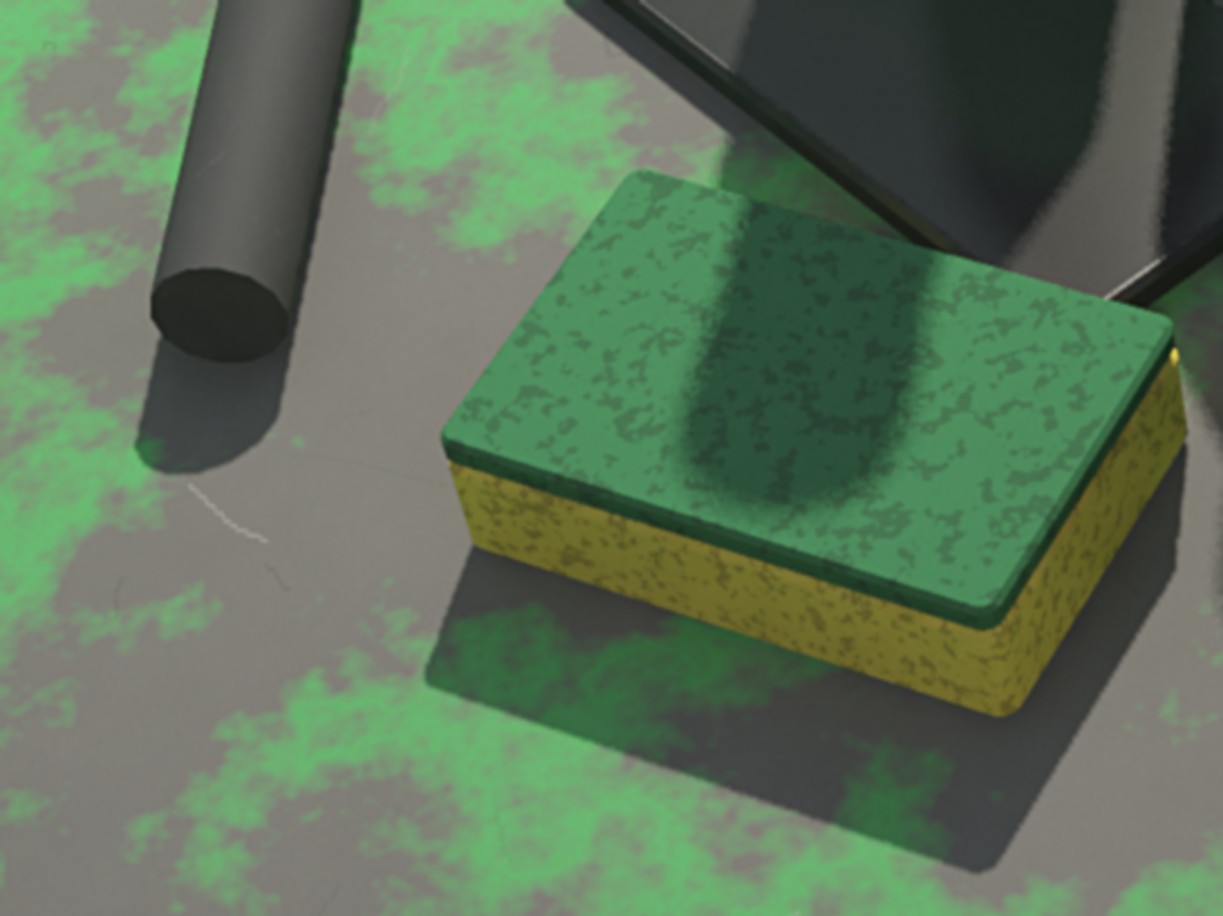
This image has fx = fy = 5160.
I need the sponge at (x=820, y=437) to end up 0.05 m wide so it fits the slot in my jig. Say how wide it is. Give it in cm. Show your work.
Depth ≈ 85.8 cm
Edges: (748, 633), (878, 237)
Apparent size = √((878 − 748)² + (633 − 237)²) = 417 px
Actual size = depth × apparent size ÷ focal length = 85.8 × 417 ÷ 5160 = 6.9 cm
